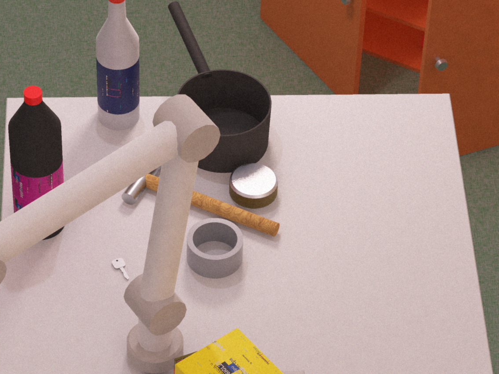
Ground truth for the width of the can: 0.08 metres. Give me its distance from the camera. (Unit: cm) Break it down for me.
True span = 8.0 cm (from the question)
Edges: (229, 186), (277, 186)
Apparent span = 277 - 229 = 48 px
Focal length ~ 2200 px
Depth = focal length * true span / apparent span = 2200 * 8.0 / 48 = 366.7 cm
